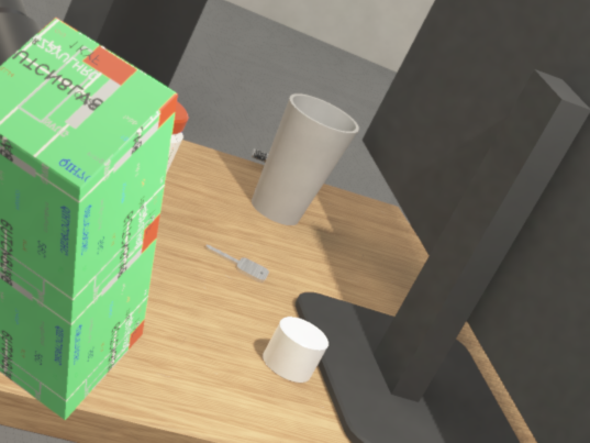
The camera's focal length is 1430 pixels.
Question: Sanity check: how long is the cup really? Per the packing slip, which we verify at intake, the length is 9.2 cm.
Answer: 9.2 cm

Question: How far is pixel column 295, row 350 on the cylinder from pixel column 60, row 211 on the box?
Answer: About 39 cm

